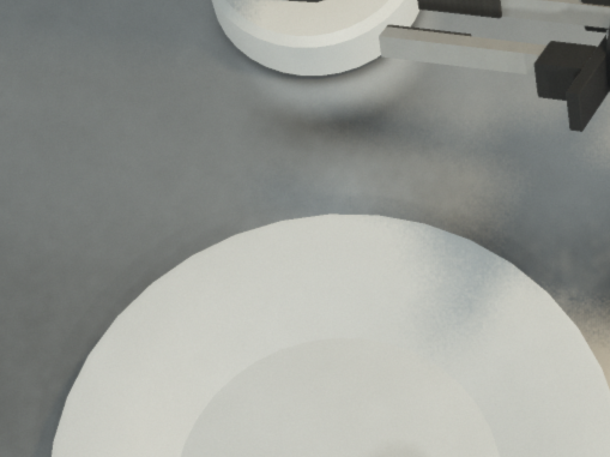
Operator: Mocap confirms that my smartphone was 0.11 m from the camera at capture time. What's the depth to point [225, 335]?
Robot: 1.32 m.
